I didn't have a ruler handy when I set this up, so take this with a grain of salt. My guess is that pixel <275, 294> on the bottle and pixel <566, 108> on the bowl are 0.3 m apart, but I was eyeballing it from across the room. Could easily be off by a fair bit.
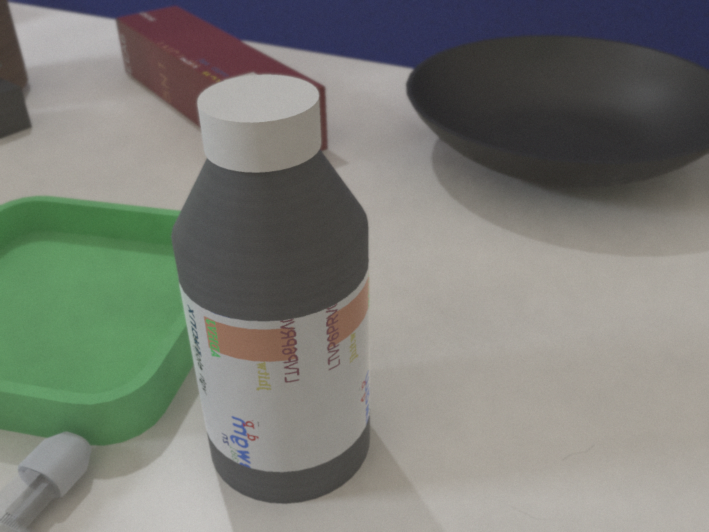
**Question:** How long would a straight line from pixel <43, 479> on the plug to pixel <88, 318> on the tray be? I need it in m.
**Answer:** 0.09

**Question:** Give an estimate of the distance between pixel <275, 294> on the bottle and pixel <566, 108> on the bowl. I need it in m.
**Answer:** 0.33

